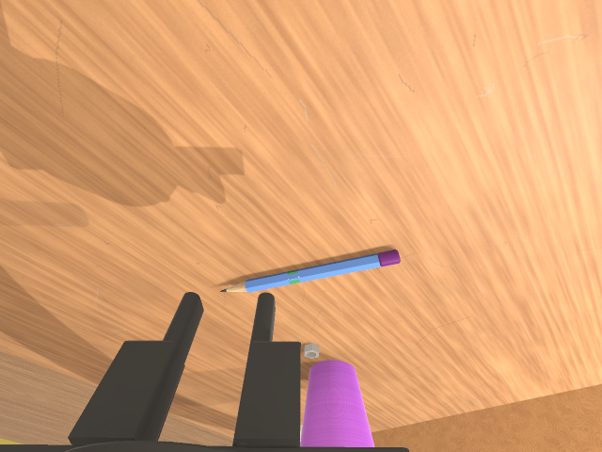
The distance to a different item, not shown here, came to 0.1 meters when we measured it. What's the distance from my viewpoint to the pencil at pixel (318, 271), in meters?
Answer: Approximately 0.178 meters.
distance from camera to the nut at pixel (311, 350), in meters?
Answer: The nut at pixel (311, 350) sits about 0.239 meters away.
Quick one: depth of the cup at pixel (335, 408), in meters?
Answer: It's roughly 0.223 meters from the lens.
